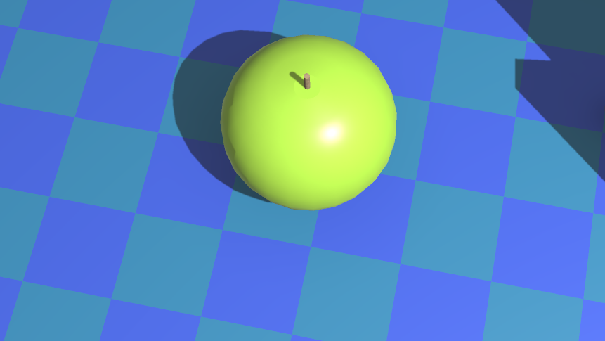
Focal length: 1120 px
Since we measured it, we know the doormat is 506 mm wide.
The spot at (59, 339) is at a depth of 509 mm.
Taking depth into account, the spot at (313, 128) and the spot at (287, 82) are 23 mm apart.
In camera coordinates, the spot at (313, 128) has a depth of 469 mm.
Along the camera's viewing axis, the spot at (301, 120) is 469 mm out.
